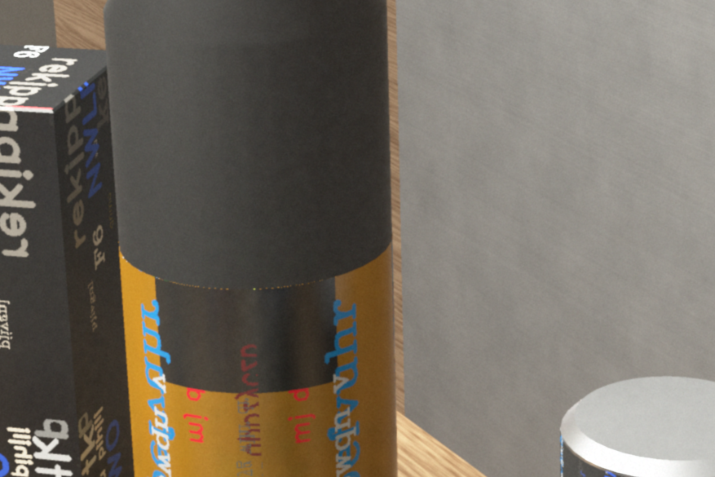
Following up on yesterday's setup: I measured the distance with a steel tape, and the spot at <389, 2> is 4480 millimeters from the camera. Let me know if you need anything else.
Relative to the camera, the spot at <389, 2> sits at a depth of 4480 millimeters.
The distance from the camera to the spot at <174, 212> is 789 millimeters.
